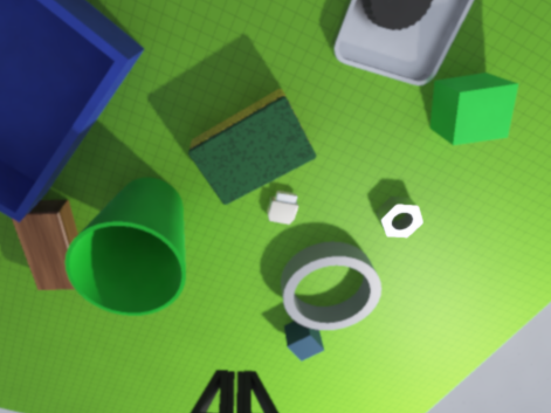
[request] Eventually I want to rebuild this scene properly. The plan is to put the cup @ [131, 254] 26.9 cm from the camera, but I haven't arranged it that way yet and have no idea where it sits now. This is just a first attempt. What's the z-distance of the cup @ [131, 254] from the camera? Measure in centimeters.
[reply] 32.9 cm
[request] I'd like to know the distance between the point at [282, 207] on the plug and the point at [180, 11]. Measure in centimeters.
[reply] 17.8 cm
